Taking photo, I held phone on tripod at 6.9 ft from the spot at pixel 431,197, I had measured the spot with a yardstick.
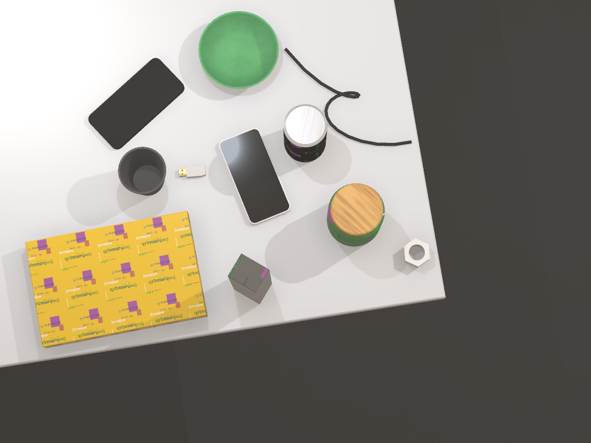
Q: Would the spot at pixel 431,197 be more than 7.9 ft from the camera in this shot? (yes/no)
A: No.
